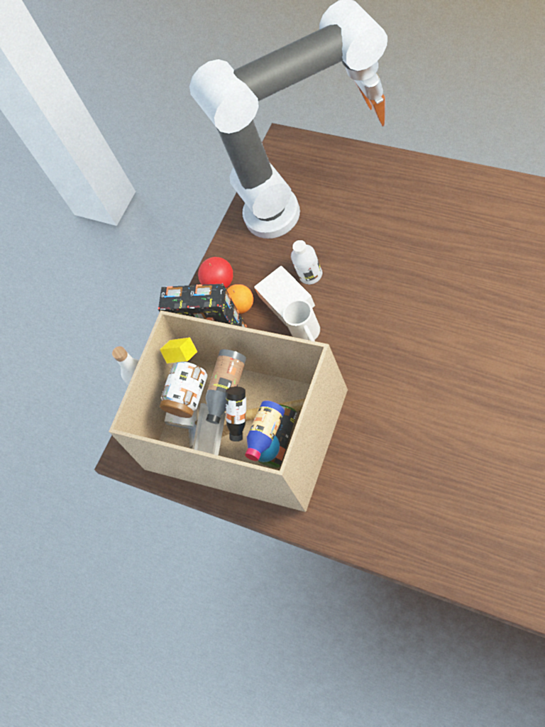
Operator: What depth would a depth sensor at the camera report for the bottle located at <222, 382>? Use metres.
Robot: Estimated at 2.32 meters.
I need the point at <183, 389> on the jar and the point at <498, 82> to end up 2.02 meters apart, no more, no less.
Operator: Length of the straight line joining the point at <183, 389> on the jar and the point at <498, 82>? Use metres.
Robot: I get 2.05 meters.
